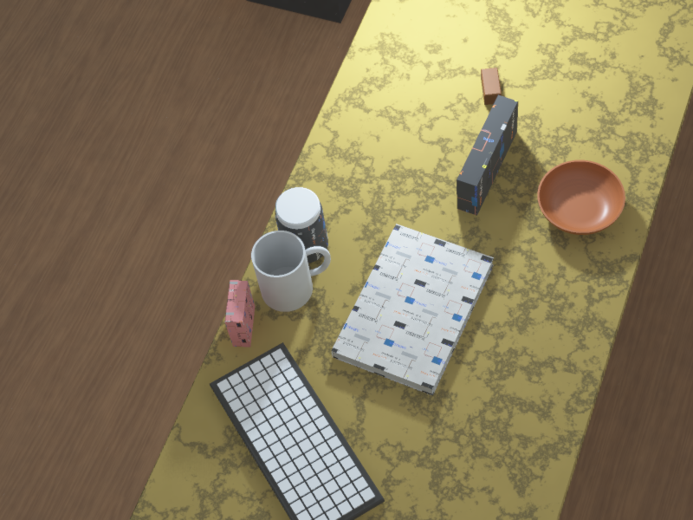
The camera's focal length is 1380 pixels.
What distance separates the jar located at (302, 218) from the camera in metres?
2.11 m.

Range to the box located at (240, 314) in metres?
2.08 m.

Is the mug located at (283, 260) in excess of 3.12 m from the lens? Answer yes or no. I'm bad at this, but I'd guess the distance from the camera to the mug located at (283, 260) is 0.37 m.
No.

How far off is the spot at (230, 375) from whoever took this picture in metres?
2.1 m.

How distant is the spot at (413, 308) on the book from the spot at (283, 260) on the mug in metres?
0.23 m.

